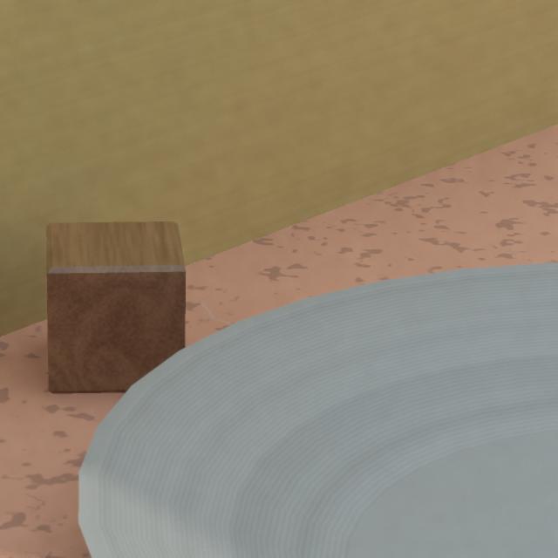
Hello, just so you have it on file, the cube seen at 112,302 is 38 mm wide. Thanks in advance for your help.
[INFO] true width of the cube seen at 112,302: 38 mm
